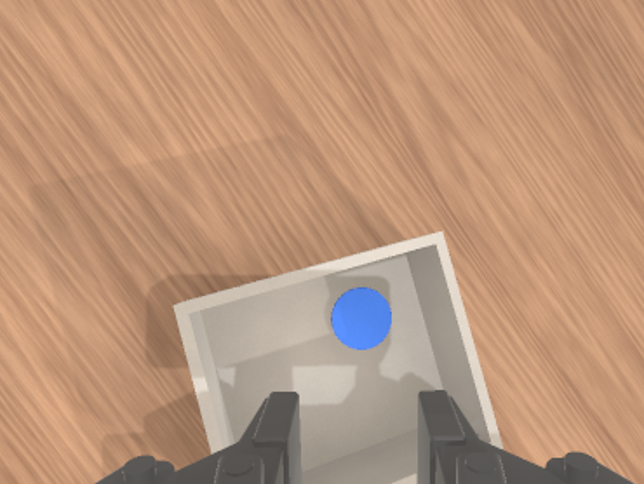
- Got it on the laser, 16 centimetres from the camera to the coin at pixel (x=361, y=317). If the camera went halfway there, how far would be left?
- Going by the figure you gave, it's 8 centimetres.
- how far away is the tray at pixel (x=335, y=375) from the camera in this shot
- The camera is 15.9 centimetres from the tray at pixel (x=335, y=375).
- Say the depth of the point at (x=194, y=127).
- The depth is 16.1 centimetres.
